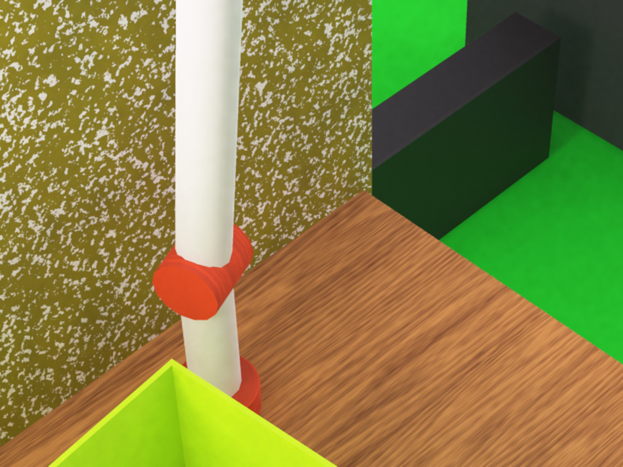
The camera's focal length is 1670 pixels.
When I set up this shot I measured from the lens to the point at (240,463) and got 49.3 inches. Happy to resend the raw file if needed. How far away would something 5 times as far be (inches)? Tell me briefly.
It works out to 246.5 inches.
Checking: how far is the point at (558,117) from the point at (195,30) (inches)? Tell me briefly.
Measured point to point, the point at (558,117) and the point at (195,30) are 70.4 inches apart.
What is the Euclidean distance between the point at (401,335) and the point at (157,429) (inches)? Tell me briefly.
A string stretched from the point at (401,335) to the point at (157,429) would measure 11.6 inches.
